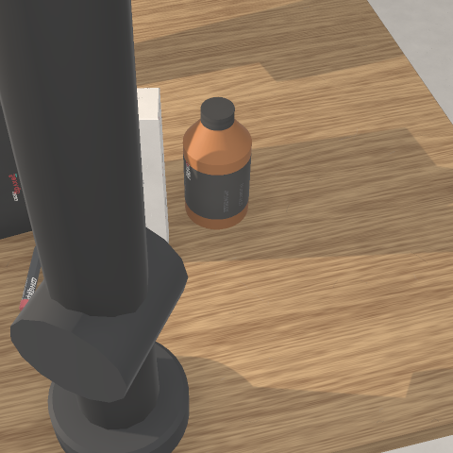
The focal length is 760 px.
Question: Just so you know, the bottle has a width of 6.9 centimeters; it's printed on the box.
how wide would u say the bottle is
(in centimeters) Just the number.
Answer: 6.9

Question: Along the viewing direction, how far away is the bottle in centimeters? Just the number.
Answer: 76.5

